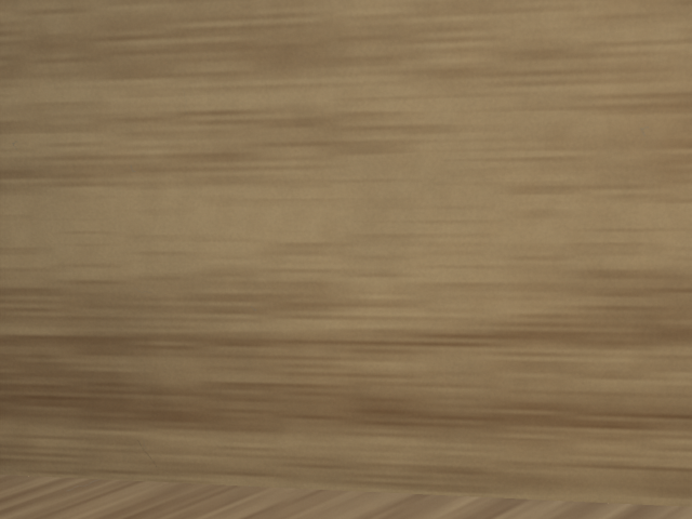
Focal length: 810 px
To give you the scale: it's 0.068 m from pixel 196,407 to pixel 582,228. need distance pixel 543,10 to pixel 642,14 ~0.013 m.
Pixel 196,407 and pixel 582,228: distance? 0.068 m.
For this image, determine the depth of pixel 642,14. ~0.107 m.
